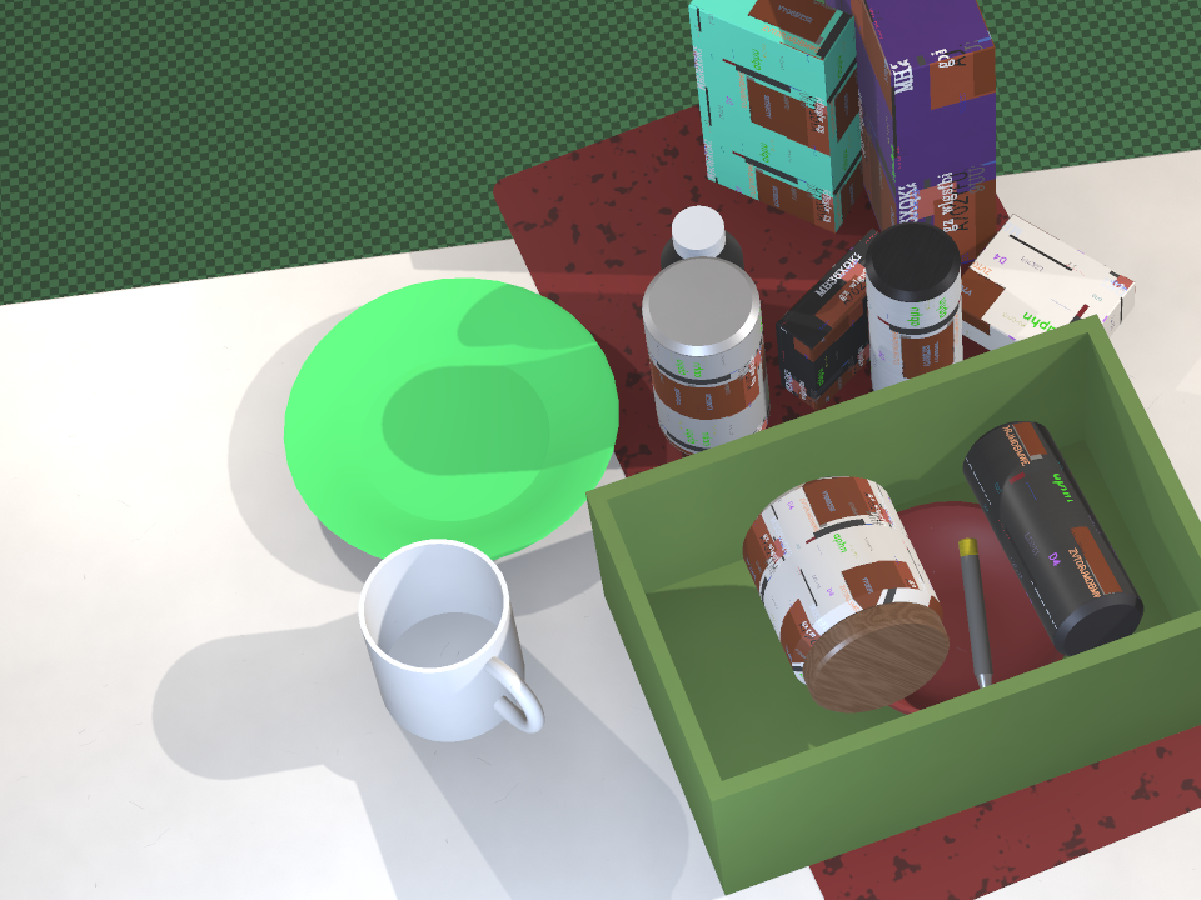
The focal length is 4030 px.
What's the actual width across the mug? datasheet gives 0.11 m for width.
0.11 m
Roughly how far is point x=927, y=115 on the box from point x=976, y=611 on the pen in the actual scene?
about 0.38 m
